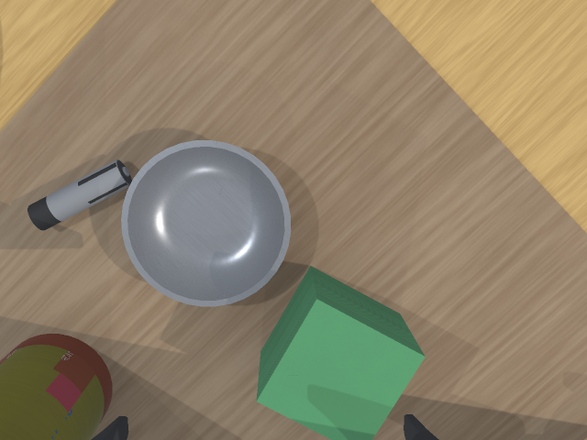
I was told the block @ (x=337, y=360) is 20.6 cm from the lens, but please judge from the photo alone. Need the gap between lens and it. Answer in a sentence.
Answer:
The block @ (x=337, y=360) sits about 25.1 cm away.
